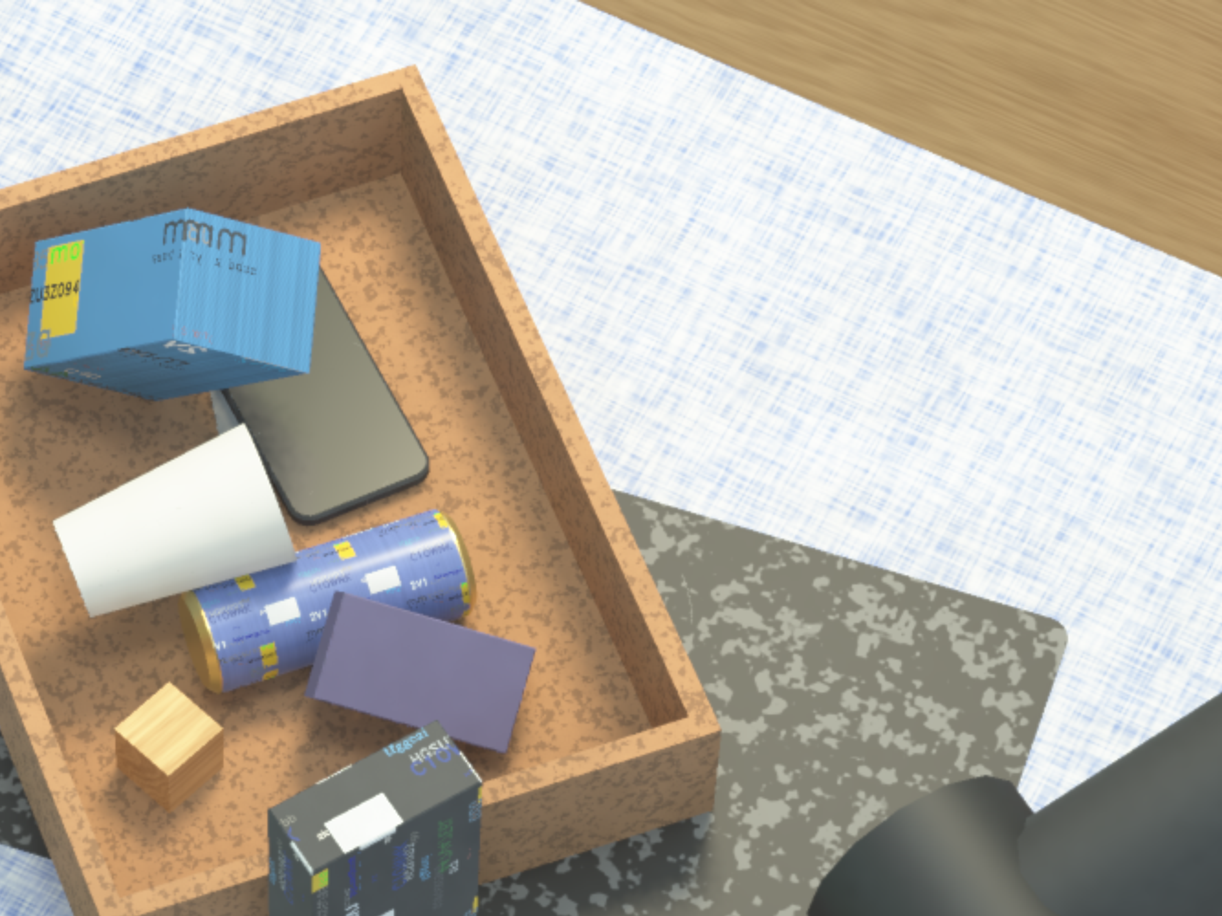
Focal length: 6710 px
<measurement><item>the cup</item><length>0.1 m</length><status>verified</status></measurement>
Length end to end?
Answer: 0.1 m
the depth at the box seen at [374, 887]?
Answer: approx. 3 m
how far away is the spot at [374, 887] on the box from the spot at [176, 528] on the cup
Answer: approx. 0.2 m
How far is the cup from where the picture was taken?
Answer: approx. 3.1 m
